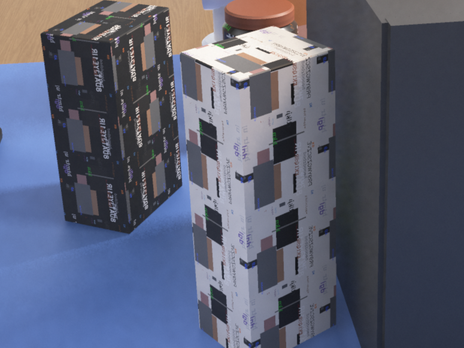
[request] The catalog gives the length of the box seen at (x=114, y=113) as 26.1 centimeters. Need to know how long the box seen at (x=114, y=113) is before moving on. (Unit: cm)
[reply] 26.1 centimeters
